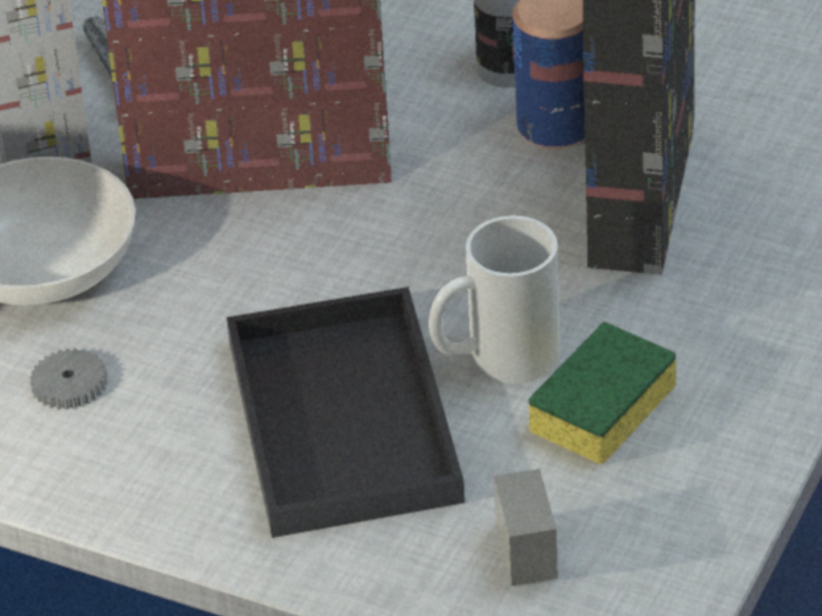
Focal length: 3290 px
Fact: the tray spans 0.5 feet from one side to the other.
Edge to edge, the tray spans 0.5 feet.
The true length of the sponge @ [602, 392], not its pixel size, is 0.4 feet.
